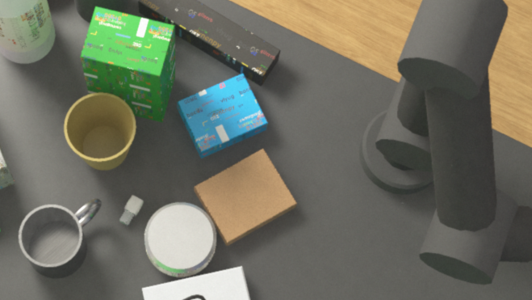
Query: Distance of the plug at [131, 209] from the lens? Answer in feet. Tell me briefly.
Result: Measured from the camera, the plug at [131, 209] is 4.7 feet away.
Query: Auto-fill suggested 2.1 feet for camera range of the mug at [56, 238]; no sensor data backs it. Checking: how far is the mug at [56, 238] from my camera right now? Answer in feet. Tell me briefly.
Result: In camera coordinates, the mug at [56, 238] has a depth of 4.7 feet.
